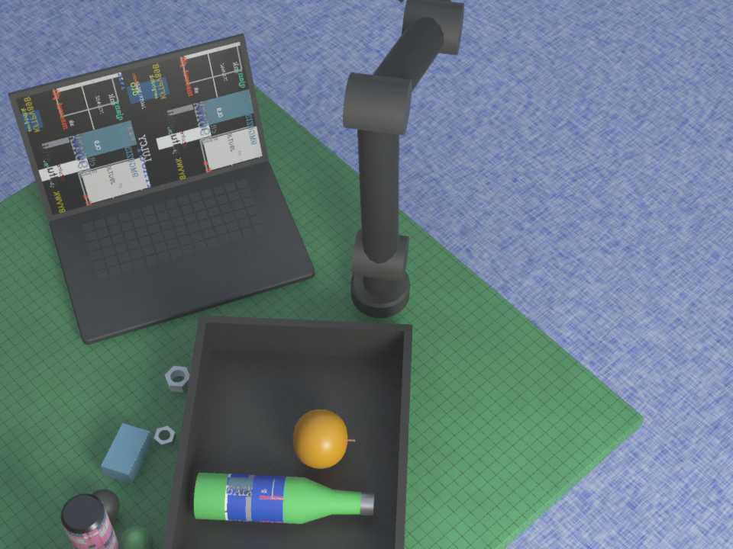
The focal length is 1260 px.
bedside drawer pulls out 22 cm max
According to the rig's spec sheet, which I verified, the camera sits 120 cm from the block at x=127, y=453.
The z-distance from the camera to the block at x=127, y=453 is 120 cm.
